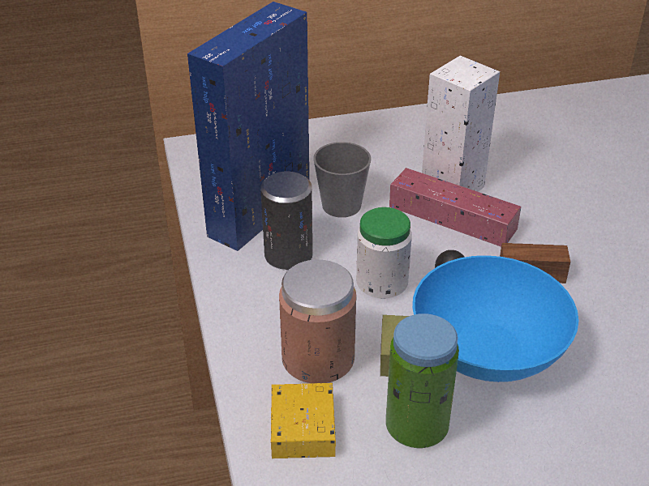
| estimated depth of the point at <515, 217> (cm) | 128.1 |
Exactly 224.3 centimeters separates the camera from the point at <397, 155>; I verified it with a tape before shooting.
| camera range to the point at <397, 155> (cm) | 224.3 |
